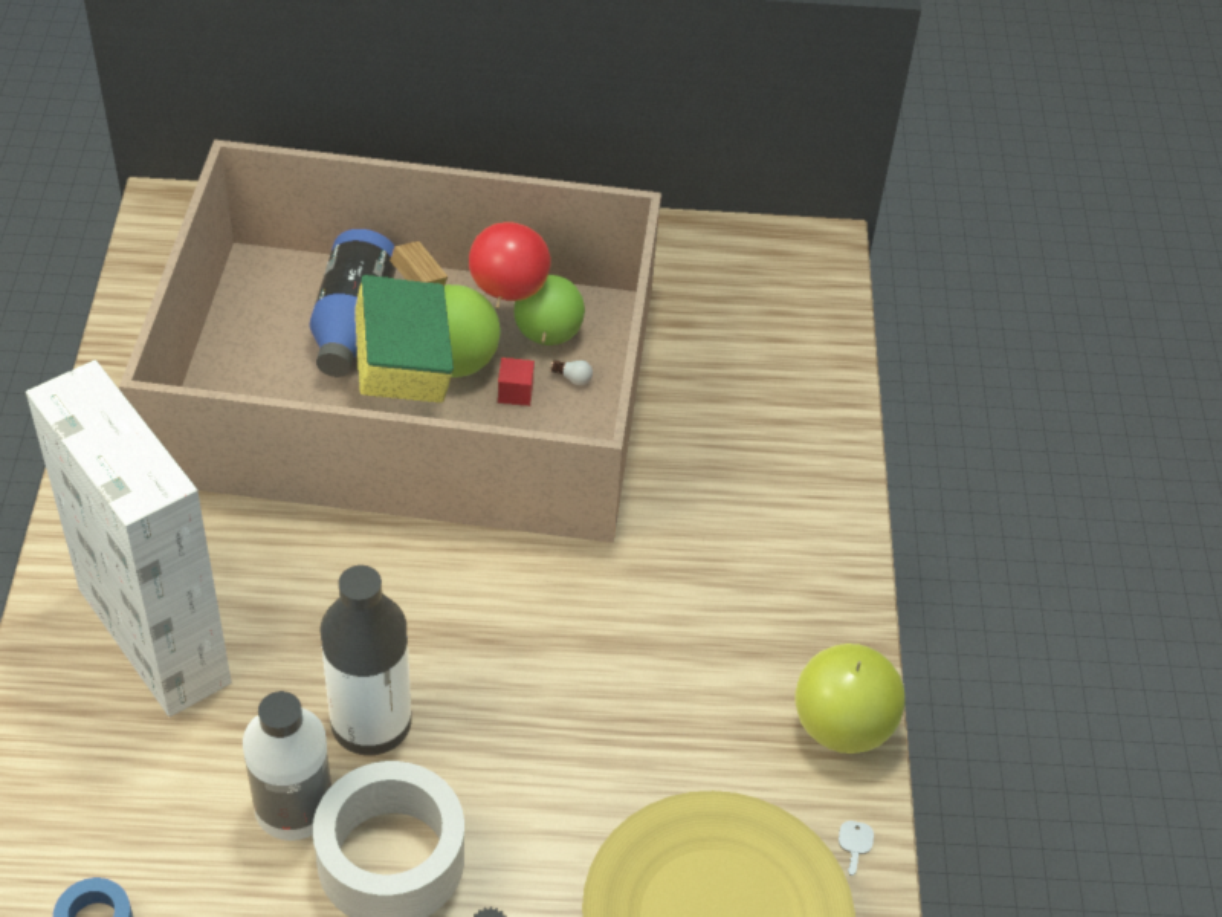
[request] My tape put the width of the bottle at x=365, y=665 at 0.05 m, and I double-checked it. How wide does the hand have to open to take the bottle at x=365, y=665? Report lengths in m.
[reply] 0.05 m.
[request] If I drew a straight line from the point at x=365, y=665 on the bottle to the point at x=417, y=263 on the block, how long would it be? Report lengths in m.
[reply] 0.36 m.
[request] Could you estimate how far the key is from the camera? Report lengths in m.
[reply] 1.2 m.
